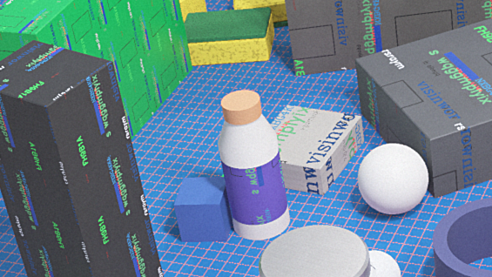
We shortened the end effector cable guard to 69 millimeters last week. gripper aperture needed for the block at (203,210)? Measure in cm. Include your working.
Distance ≈ 100.4 cm
Endpoints: (175, 210), (229, 208)
Size in pixels = √((229 - 175)² + (210 - 208)²) = 54 px
Focal length ≈ 1250 px
Physical size = distance · size in pixels / focal length = 100.4 · 54 / 1250 = 4.3 cm
